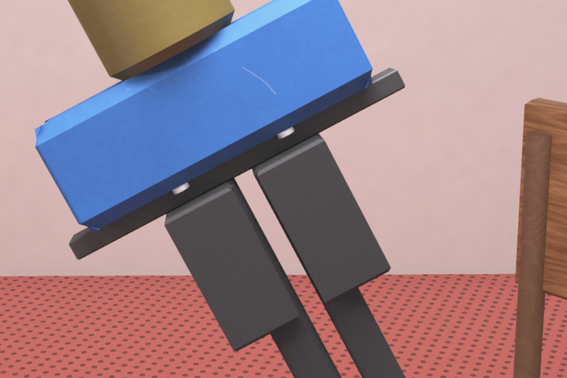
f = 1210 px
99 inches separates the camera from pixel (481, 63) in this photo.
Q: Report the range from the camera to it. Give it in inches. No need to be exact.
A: 99 inches
